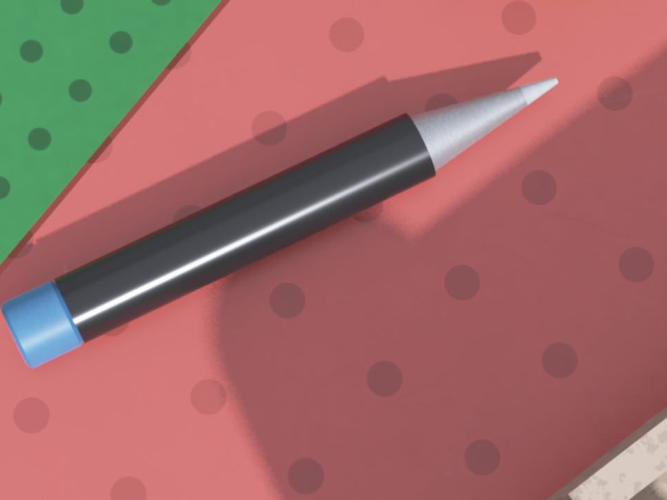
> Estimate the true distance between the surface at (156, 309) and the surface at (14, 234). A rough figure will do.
28 inches
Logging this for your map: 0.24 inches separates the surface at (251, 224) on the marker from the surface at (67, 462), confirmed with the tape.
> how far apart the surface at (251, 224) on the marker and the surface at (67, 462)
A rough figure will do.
Roughly 3 inches. The 0.24 inches figure must have the wrong number or unit.
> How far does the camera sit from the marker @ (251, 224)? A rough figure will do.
25 inches
